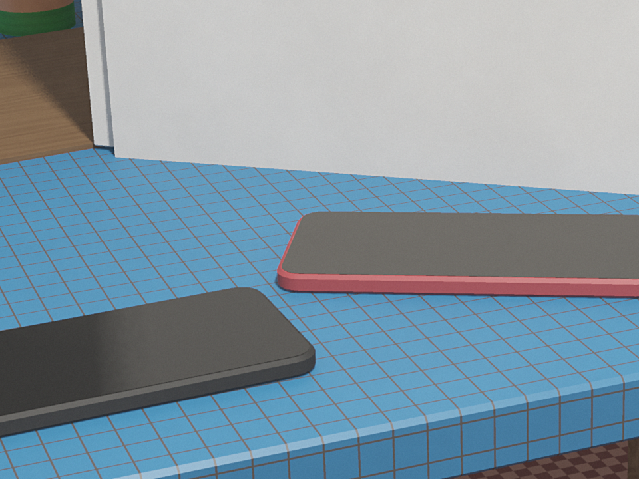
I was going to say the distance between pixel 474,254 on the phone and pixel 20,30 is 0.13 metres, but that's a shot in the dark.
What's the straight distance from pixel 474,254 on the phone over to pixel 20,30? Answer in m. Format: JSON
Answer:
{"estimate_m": 0.471}
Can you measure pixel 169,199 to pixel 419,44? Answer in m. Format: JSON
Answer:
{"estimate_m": 0.136}
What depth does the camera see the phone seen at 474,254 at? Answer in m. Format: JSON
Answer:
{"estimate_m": 0.791}
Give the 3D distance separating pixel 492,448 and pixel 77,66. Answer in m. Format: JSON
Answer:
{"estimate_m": 0.486}
